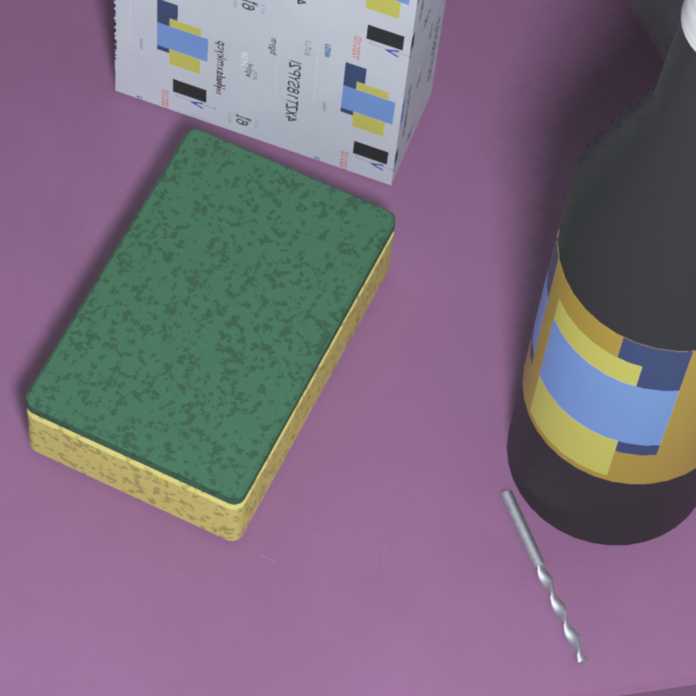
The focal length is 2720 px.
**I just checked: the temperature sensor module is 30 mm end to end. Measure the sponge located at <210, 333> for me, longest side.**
roughly 110 mm

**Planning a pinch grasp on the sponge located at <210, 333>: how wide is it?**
roughly 73 mm

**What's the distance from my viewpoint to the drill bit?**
roughly 781 mm

